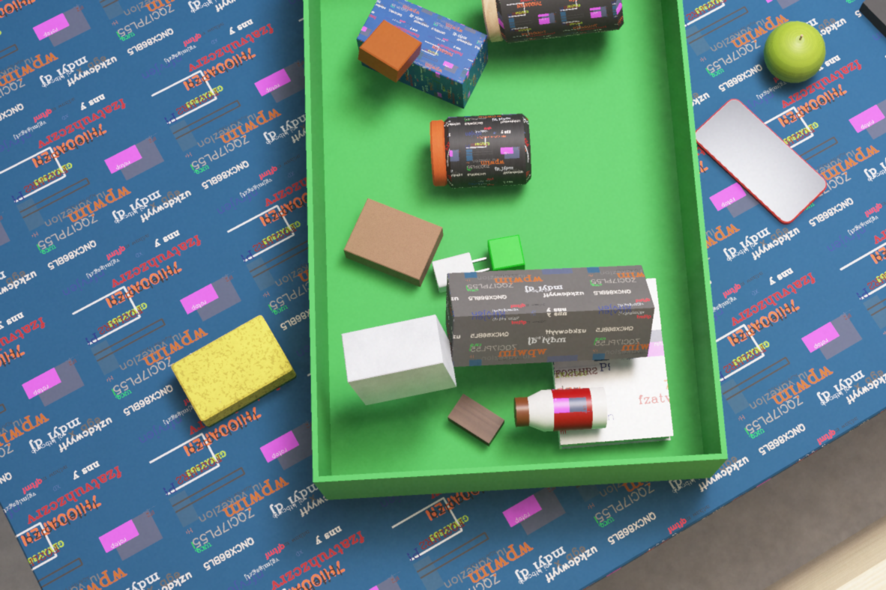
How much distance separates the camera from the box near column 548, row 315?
About 1.44 metres from the camera.
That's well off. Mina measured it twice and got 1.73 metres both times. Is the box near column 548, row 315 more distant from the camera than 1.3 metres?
yep
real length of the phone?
0.18 metres.
